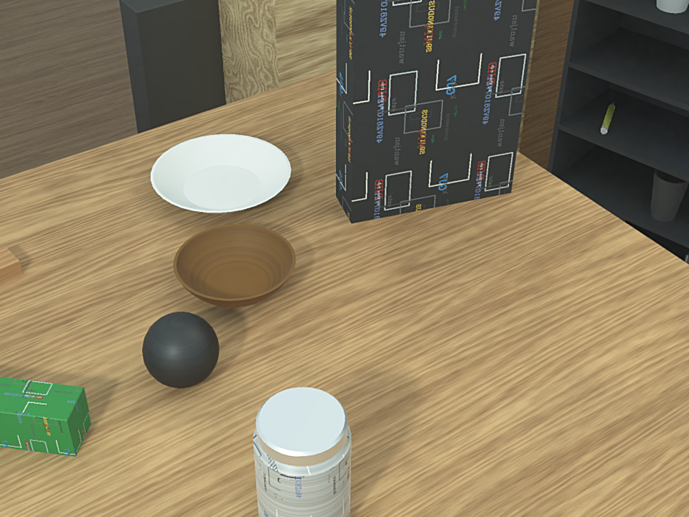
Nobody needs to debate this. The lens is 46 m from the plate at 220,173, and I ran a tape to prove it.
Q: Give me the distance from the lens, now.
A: I think there's been a mix-up: it looks like 45.6 inches, not 46 m.
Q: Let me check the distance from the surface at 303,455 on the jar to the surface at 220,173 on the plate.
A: 20.5 inches
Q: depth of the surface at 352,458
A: 33.1 inches
